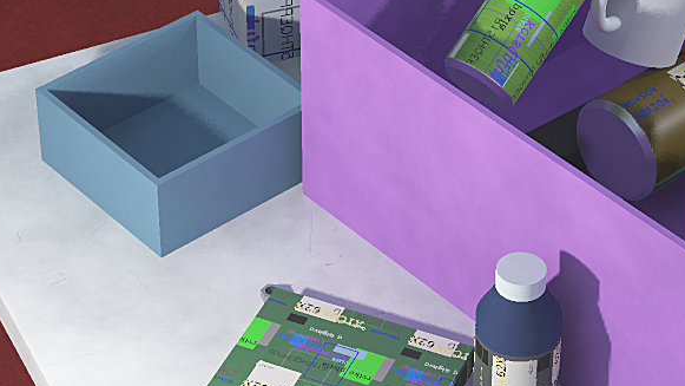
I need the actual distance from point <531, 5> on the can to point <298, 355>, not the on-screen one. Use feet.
1

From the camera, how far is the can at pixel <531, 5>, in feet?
6

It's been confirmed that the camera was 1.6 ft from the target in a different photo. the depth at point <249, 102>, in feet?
6

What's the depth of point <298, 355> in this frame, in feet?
6

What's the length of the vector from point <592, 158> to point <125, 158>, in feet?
1

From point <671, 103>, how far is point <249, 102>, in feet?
1

